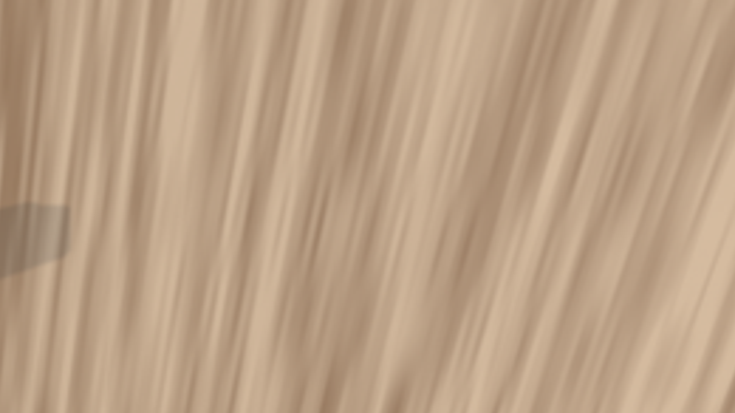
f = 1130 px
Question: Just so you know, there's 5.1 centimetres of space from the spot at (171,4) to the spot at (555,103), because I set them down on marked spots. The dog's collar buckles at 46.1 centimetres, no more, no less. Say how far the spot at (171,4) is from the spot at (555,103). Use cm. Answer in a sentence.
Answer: No need to estimate: it's 5.1 centimetres.

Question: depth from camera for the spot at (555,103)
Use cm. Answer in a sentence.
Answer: The depth is 15 centimetres.

